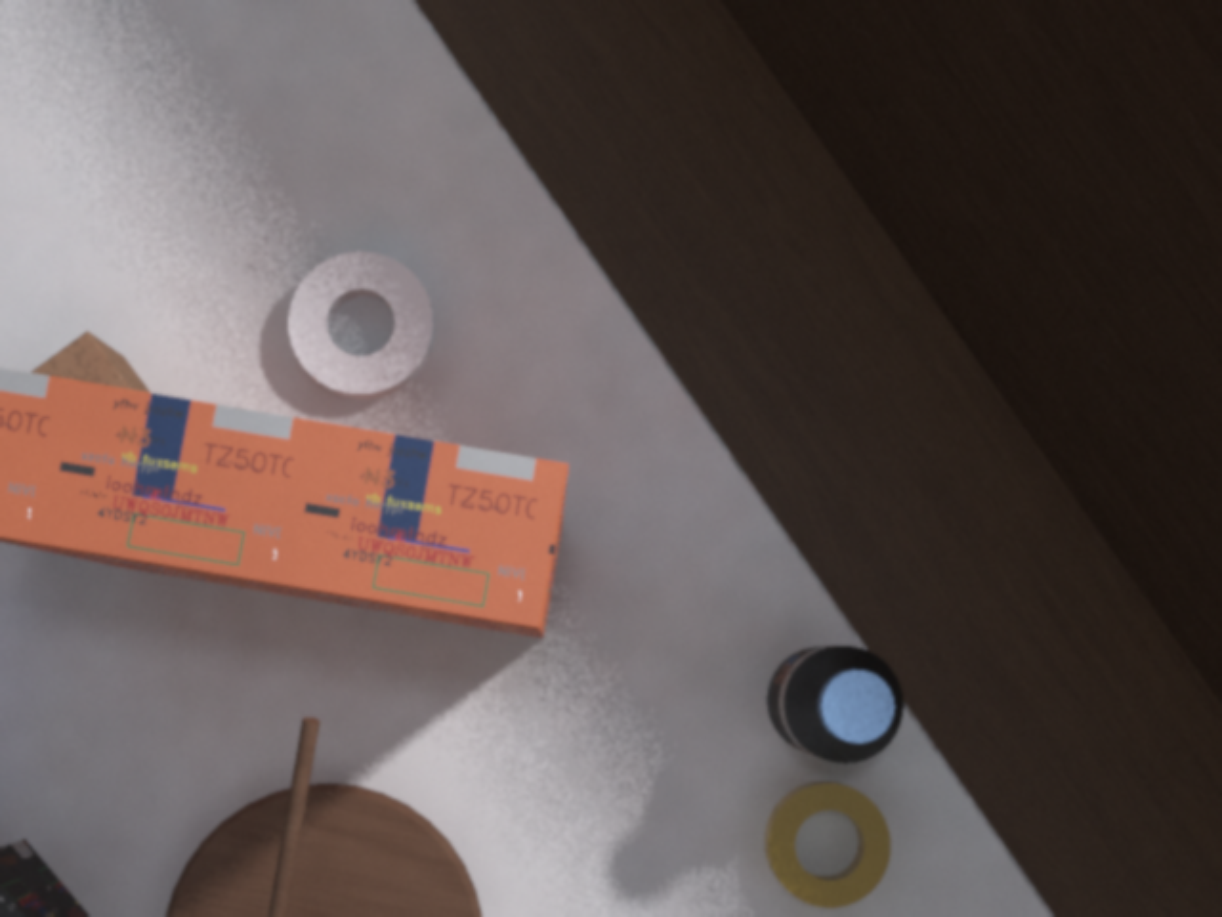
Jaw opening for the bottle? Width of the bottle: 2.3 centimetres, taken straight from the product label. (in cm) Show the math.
True size = 2.3 cm, as given
So the width is 2.3 cm.
